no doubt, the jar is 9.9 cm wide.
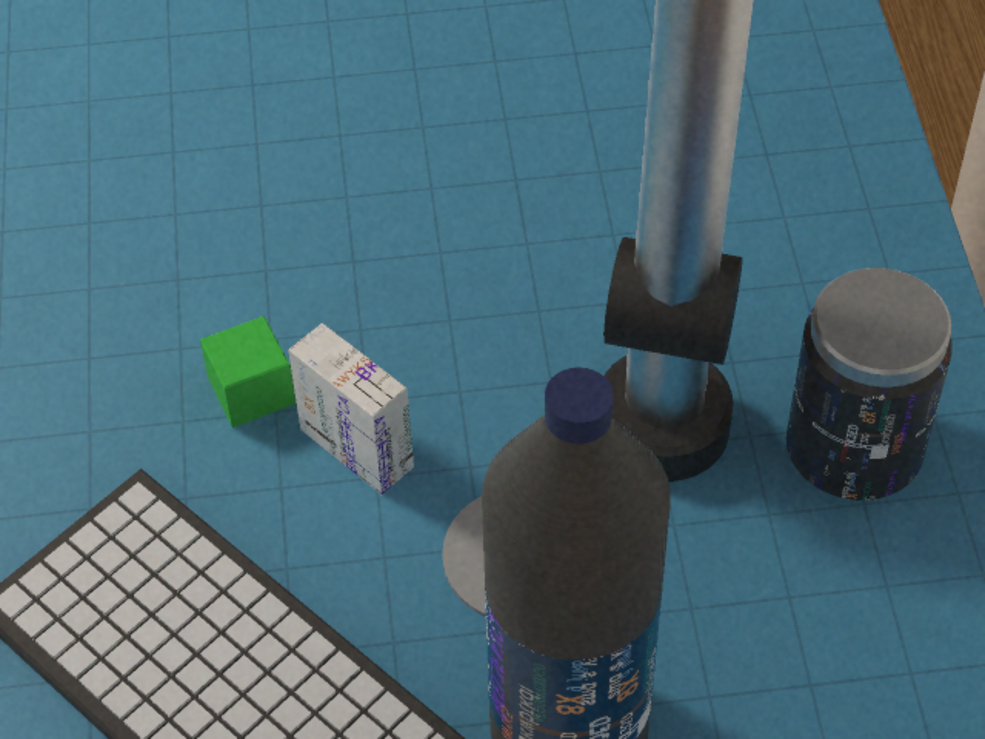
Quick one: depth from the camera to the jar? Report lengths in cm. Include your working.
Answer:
Actual span = 9.9 cm (from the question)
Opposite edges: (797, 366), (938, 401)
Apparent span = sqrt((938 - 797)**2 + (401 - 366)**2) = 145 px
Focal length ~ 2040 px
Distance from the camera = focal length * actual span / apparent span = 2040 * 9.9 / 145 = 139.3 cm
